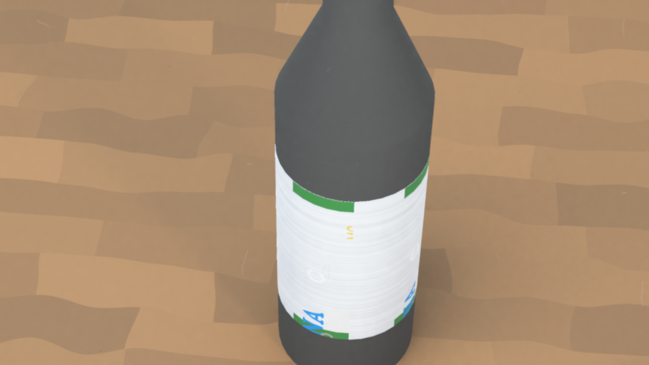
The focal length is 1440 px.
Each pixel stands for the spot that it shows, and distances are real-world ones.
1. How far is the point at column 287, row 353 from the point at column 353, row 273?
About 4.1 inches.
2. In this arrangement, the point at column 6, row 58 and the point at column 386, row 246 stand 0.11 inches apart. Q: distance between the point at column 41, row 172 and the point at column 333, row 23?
About 12.7 inches.
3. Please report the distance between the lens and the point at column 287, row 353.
About 31.8 inches.
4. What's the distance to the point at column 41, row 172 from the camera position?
About 35.3 inches.
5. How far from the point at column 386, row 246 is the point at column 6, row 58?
About 14.5 inches, going by the photo. Is 0.11 inches a typo?
